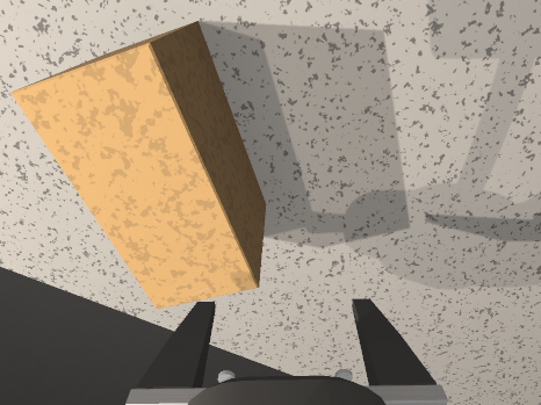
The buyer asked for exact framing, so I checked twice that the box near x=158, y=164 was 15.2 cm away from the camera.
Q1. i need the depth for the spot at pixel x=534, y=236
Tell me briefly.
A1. Depth: 26.4 cm.

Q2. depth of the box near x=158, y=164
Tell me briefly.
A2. The stated value is 15.2 cm.

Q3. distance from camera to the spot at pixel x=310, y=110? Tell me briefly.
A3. The depth is 22.4 cm.

